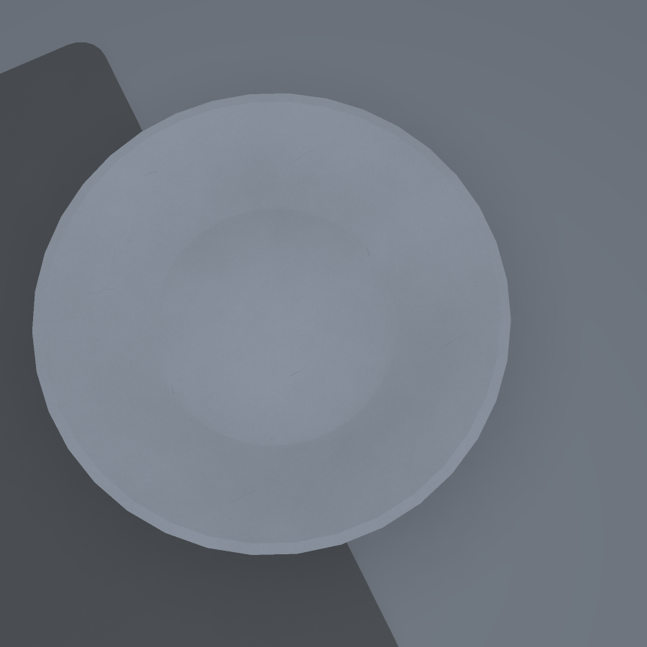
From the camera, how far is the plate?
Looks like 23.6cm.
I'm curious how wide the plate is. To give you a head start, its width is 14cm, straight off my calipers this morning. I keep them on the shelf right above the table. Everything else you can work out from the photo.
14cm wide.
